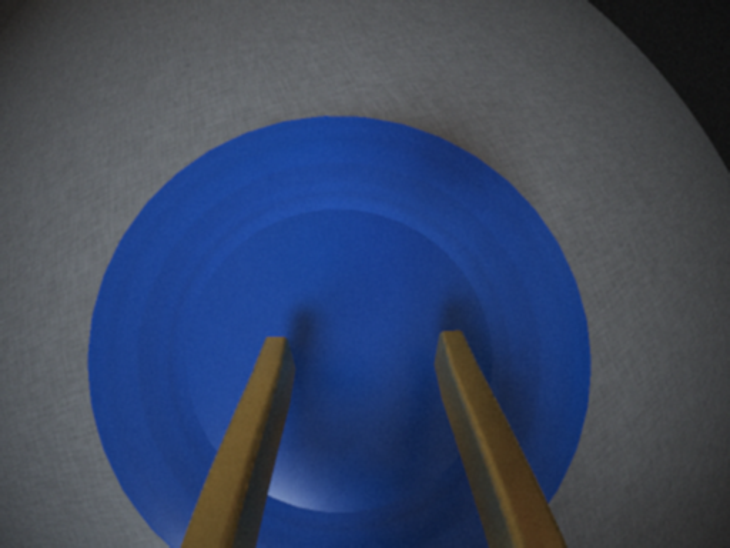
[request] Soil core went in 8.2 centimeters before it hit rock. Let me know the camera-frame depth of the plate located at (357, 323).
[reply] ~16 centimeters.
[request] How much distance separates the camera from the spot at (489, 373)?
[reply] ~15.7 centimeters.
